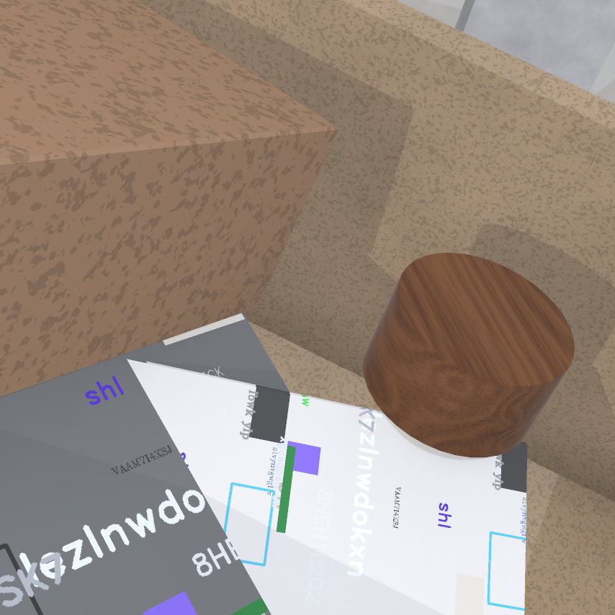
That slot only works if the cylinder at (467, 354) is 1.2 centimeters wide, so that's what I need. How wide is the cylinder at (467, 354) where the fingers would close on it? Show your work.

Distance ≈ 30.7 cm
Endpoints: (383, 314), (550, 397)
Span in pixels = √((550 − 383)² + (397 − 314)²) = 186 px
Focal length ≈ 1120 px
Real span = distance × span in pixels ÷ focal length = 30.7 × 186 ÷ 1120 = 5.1 cm
